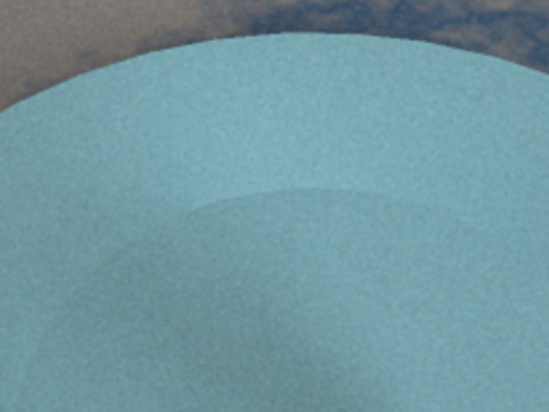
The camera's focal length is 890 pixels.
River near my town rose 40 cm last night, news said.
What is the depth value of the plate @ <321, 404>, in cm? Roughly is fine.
16 cm
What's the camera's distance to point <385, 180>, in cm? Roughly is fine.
19 cm
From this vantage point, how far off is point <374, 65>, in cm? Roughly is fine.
21 cm
